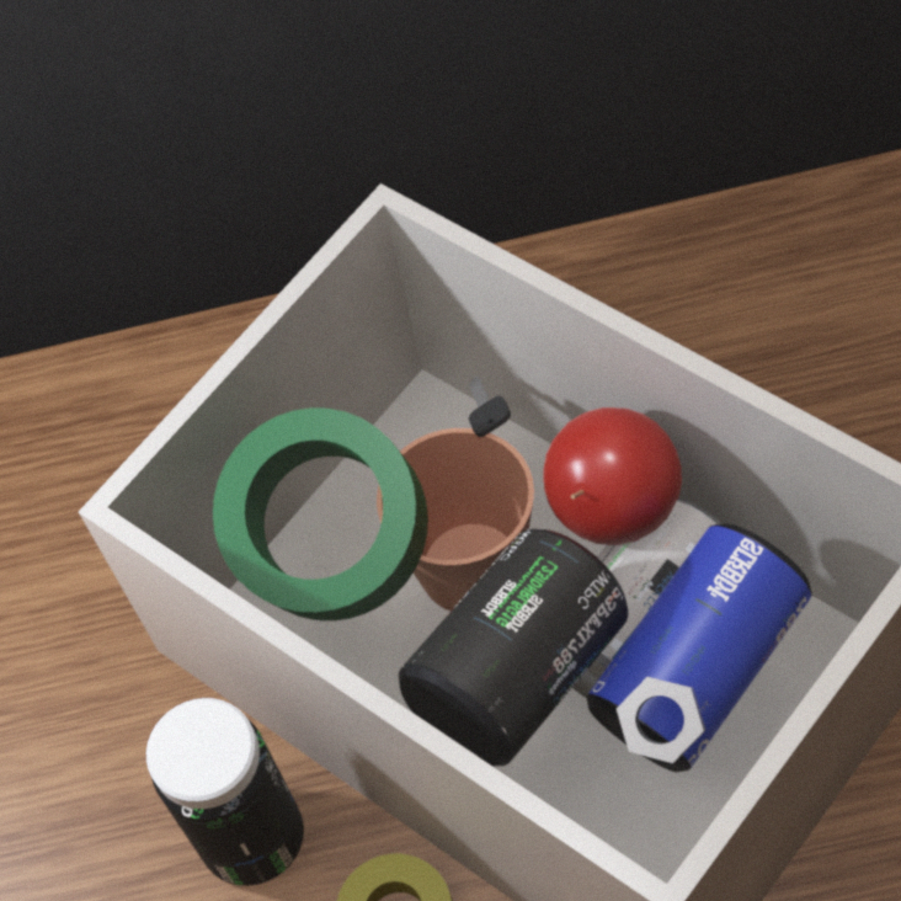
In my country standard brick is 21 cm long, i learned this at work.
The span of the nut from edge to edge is 4 cm.
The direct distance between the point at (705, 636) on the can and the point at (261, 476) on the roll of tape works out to 26 cm.
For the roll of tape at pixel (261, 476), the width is 12 cm.
